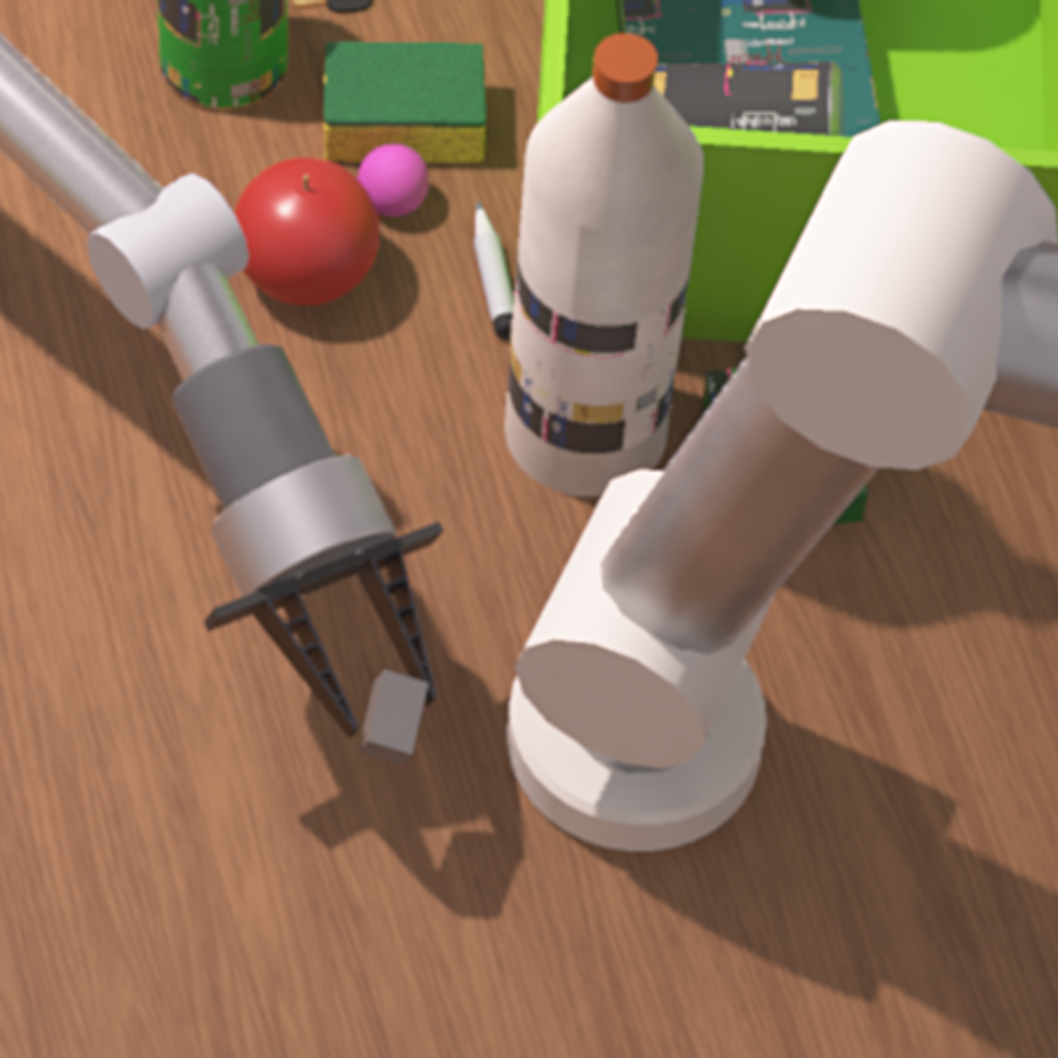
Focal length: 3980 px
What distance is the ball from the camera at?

2.21 m

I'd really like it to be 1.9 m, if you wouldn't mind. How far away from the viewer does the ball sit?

2.21 m

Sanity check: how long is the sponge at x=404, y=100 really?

0.09 m

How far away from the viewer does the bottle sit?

1.98 m

